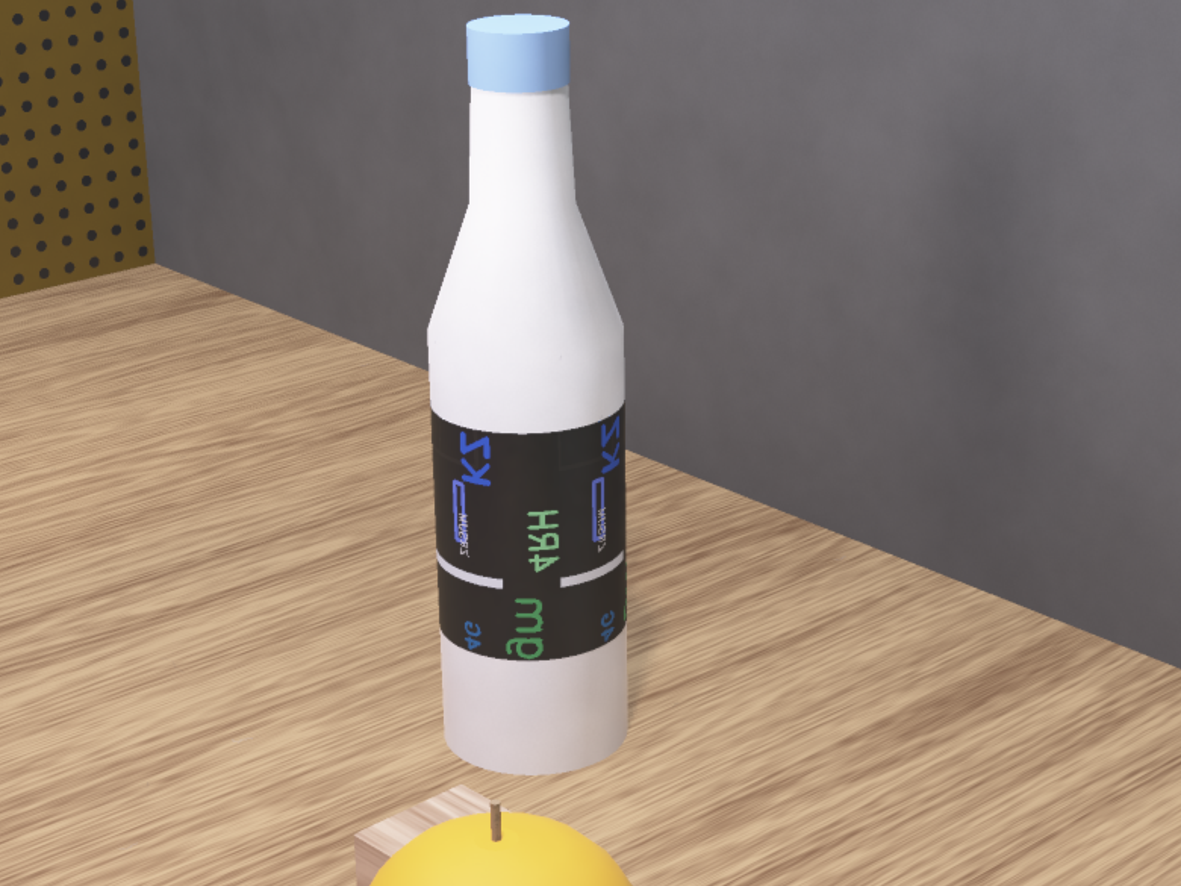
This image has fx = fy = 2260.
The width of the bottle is 5.8 centimetres.
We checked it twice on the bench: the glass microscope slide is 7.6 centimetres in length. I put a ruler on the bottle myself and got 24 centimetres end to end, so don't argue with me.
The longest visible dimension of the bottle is 24 centimetres.
